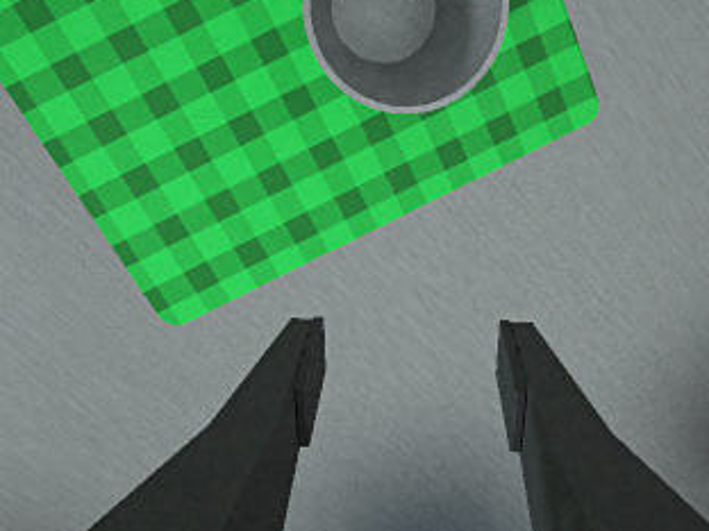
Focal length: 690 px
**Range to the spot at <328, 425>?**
Close to 45.1 centimeters.

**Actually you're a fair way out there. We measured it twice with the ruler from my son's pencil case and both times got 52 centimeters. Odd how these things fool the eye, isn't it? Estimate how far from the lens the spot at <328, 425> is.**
The answer is 52 centimeters.

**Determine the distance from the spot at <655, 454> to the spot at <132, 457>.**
Straight line: 40.8 centimeters.

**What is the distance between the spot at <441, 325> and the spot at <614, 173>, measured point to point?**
It comes to 16.3 centimeters.

